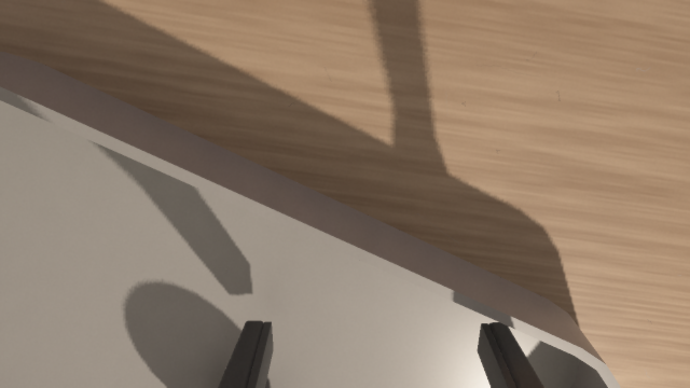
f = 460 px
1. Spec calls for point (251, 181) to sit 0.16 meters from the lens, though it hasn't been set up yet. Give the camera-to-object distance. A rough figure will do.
0.13 meters.
